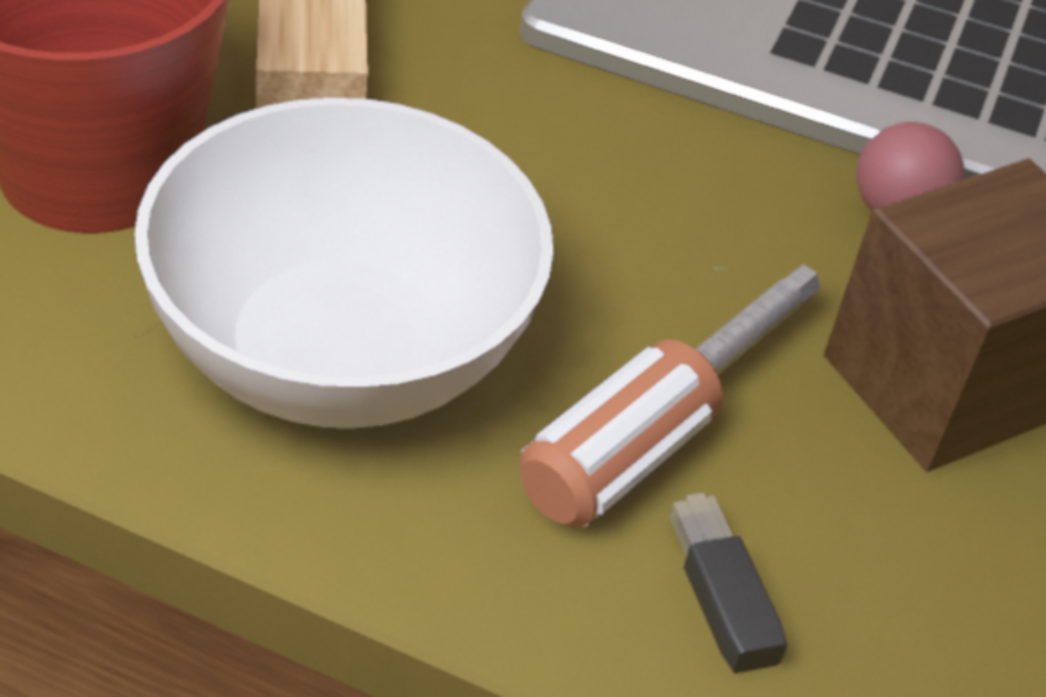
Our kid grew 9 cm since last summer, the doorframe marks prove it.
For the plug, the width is 1.7 cm.
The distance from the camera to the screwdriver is 46.3 cm.
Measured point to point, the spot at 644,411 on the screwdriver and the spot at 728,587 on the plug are 5.1 cm apart.
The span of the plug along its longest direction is 5 cm.
